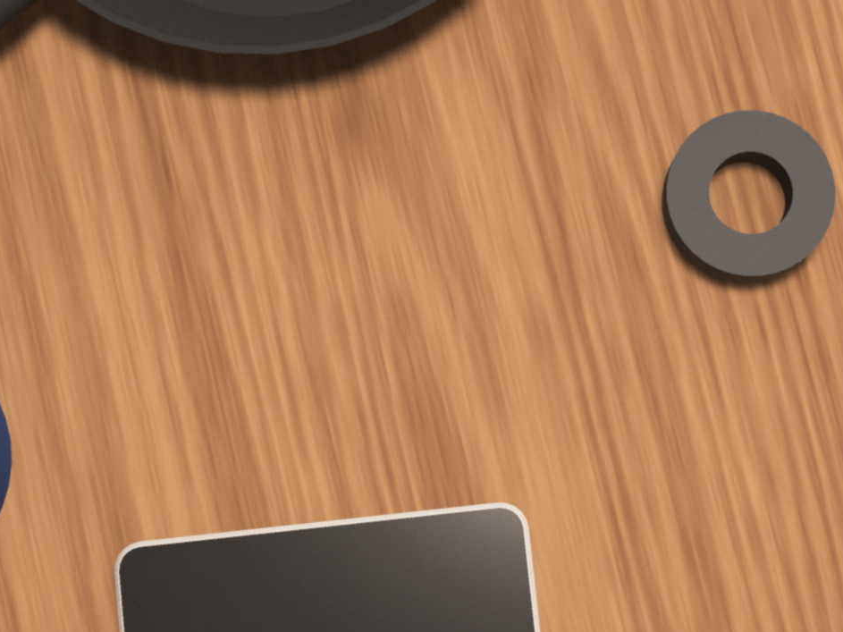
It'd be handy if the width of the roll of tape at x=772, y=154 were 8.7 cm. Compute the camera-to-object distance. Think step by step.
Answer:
Real span ≈ 6.7 cm
Edges: (685, 258), (809, 134)
Span in pixels = √((809 - 685)² + (258 - 134)²) = 175 px
Focal length ≈ 1850 px
Distance = focal length × real span / span in pixels = 1850 × 6.7 / 175 = 70.8 cm
